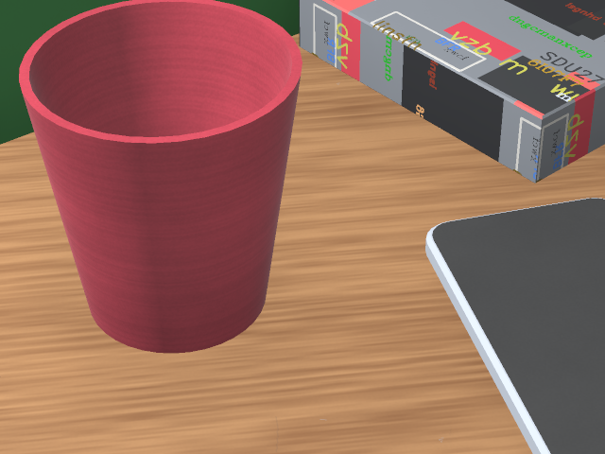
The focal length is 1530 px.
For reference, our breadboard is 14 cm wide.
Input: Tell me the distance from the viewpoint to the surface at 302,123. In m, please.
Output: Around 0.587 metres
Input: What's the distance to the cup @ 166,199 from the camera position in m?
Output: Around 0.434 metres
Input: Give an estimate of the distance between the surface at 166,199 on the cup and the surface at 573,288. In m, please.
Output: Around 0.142 metres
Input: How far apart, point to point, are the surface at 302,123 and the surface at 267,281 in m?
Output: Around 0.11 metres
